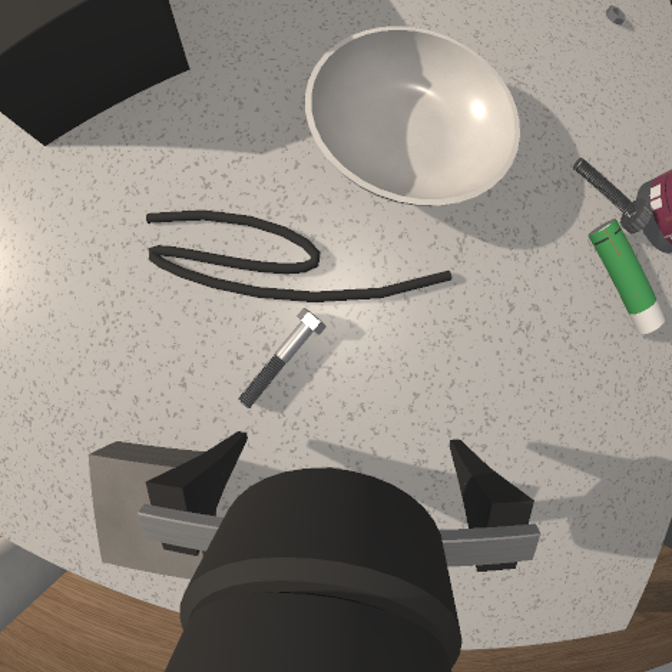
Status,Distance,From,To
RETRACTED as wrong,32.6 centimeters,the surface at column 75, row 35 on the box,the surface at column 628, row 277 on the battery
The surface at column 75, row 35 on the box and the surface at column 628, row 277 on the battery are 32.3 centimeters apart.
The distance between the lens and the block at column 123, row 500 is 16.6 centimeters.
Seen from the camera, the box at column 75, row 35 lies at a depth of 13.3 centimeters.
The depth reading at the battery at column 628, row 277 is 19.1 centimeters.
